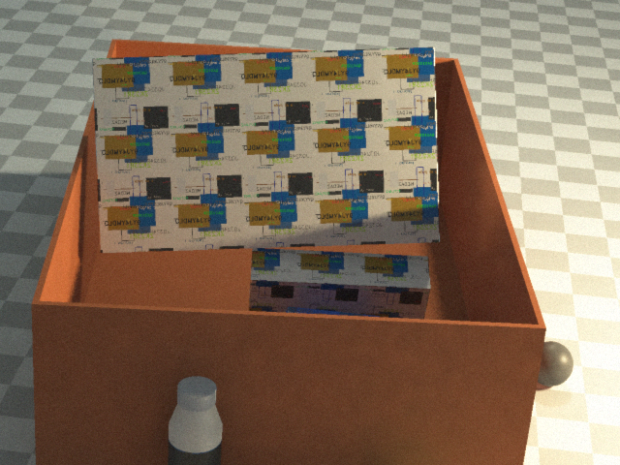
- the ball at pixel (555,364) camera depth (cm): 130.9
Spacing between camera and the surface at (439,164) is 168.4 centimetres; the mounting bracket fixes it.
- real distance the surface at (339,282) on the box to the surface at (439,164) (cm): 42.1
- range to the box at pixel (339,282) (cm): 130.4
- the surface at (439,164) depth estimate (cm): 168.4
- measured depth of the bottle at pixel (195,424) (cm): 108.2
